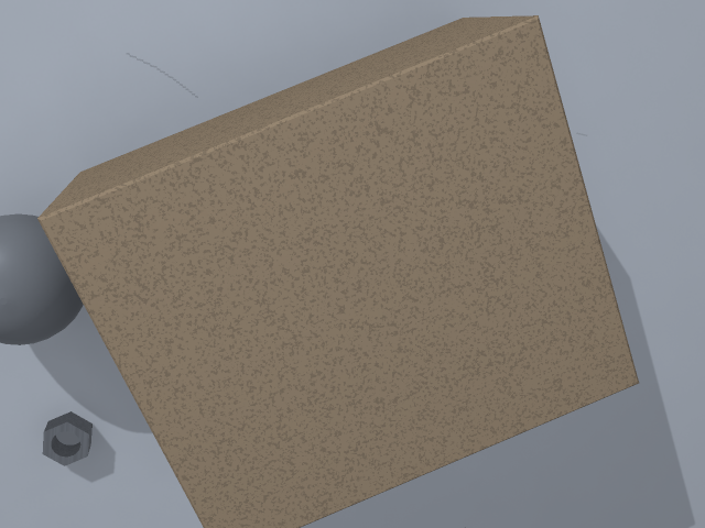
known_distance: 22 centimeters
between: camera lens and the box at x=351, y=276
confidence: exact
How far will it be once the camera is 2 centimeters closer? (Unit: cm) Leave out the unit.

20

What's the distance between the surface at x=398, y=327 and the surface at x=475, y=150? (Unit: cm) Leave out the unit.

5.5

